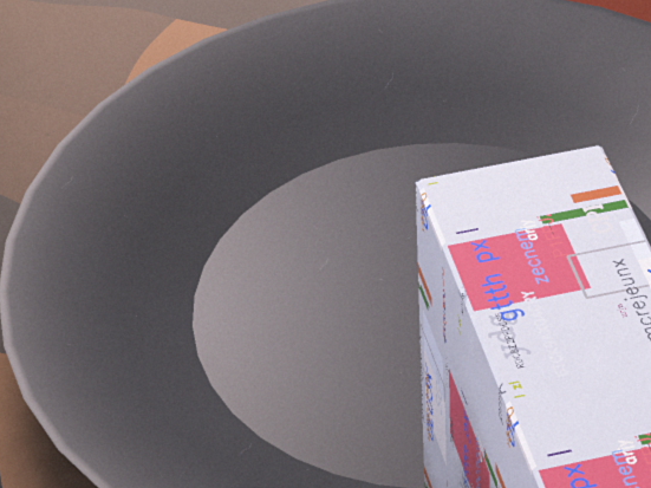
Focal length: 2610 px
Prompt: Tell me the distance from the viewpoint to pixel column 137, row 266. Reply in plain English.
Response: It's roughly 74.1 cm from the lens.

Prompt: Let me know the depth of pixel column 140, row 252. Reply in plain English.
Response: Depth: 74.5 cm.

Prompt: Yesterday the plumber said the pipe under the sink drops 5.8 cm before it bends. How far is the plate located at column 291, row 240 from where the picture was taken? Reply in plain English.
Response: About 75.5 cm.

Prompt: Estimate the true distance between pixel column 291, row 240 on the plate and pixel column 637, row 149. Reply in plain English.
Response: I get 10.7 cm.

